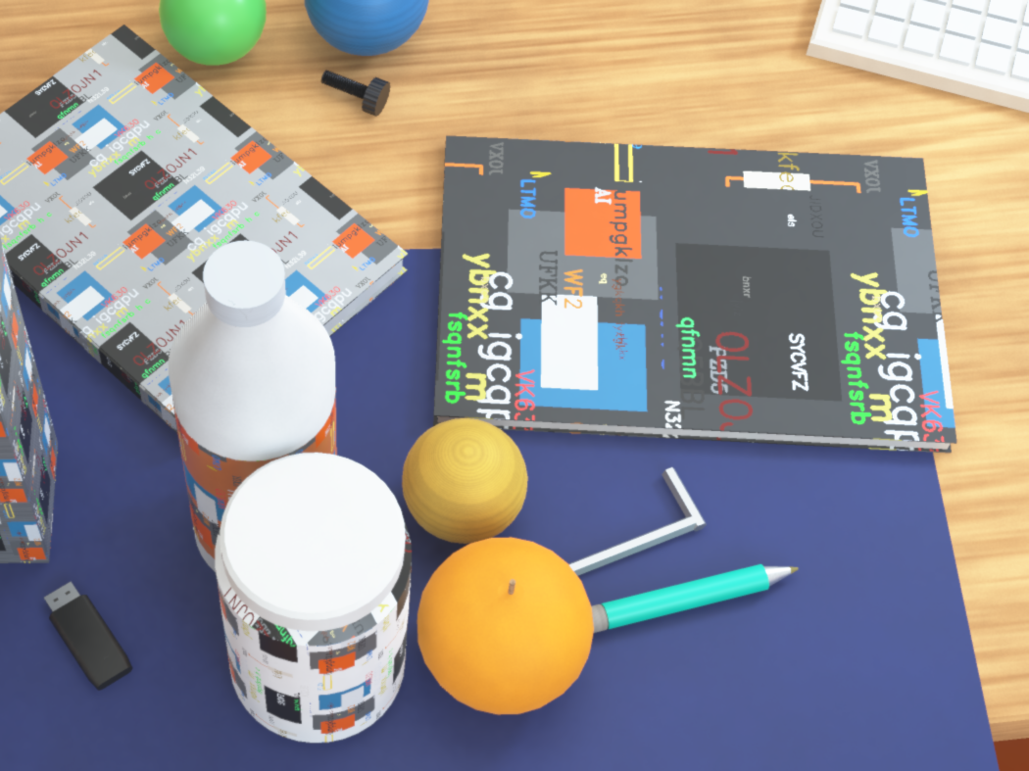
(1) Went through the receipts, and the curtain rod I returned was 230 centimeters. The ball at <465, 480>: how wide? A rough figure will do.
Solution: 6 centimeters
